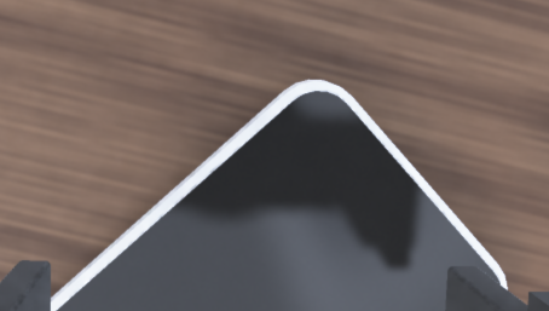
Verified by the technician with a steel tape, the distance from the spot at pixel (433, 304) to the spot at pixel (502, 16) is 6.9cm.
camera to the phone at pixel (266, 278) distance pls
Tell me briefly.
Depth: 14.3cm.
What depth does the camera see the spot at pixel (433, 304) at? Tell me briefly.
Depth: 14.9cm.
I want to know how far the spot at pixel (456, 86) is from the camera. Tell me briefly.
Depth: 14.7cm.
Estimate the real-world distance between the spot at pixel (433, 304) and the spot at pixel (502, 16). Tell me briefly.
Based on your figure, 6.9cm.
